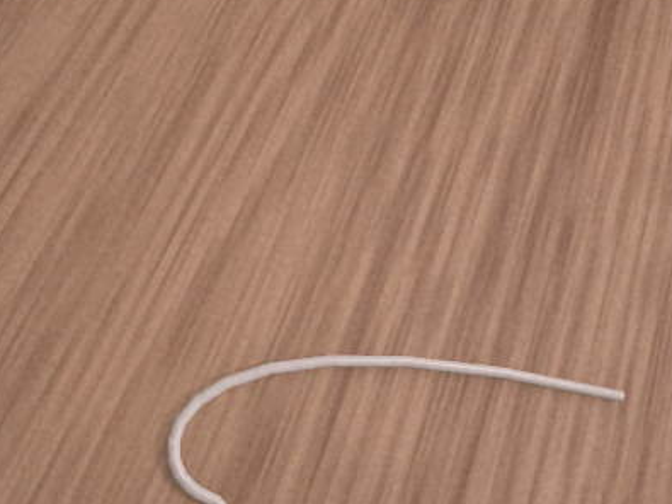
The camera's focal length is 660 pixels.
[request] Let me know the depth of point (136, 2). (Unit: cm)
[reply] 26.5 cm.
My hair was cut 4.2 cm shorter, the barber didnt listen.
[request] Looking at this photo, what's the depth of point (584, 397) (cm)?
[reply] 25.9 cm or so.
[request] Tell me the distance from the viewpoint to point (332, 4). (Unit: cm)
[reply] 29 cm from the camera.
